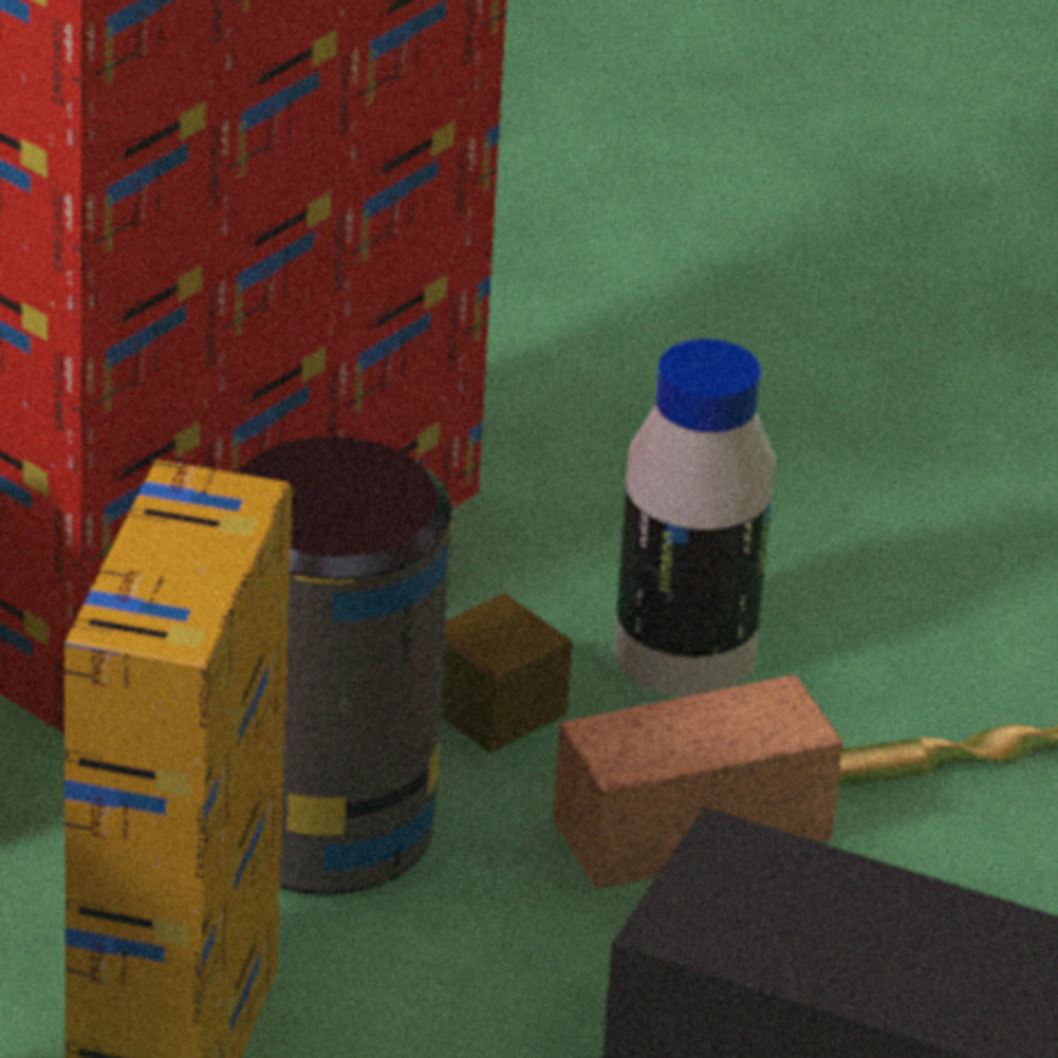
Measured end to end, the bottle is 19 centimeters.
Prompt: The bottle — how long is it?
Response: 19 centimeters, going by the figure you gave.

